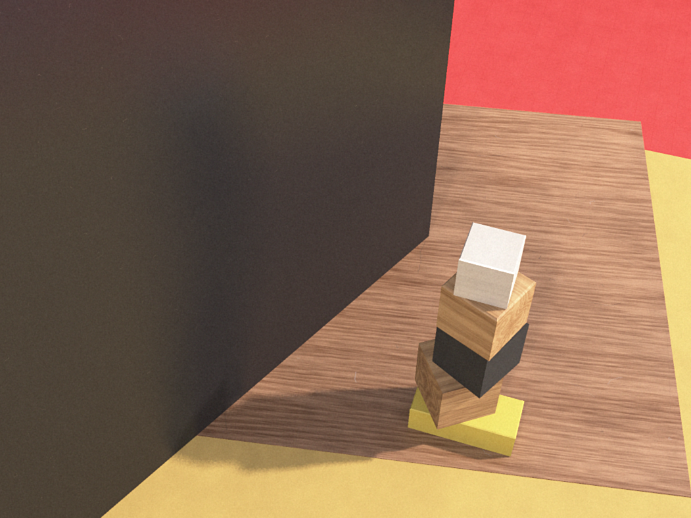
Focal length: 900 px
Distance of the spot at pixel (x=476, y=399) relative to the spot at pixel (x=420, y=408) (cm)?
About 3.5 cm.

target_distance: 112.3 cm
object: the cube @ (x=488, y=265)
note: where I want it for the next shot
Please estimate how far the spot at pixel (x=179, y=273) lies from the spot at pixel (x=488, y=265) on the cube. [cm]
It comes to 14.1 cm.

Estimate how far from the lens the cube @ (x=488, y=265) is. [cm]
Estimated at 39.9 cm.

